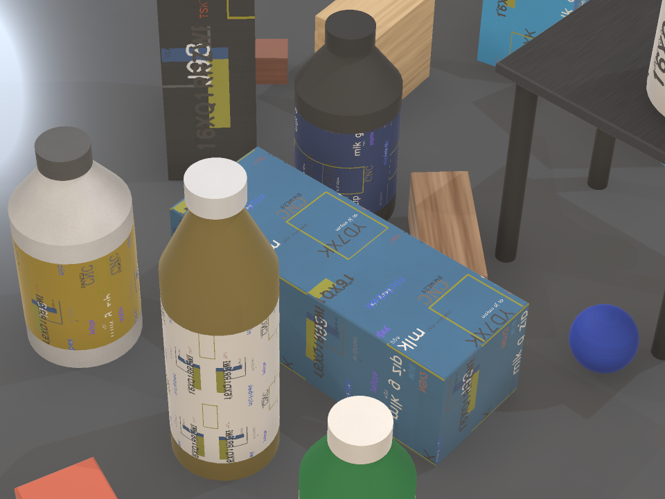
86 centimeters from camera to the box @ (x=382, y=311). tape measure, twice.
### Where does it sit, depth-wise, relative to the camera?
86 centimeters

